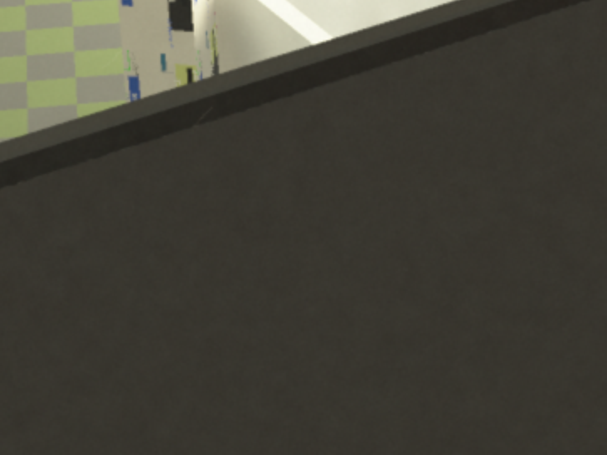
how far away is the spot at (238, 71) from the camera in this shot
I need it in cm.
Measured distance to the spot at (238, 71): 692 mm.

69.2 cm

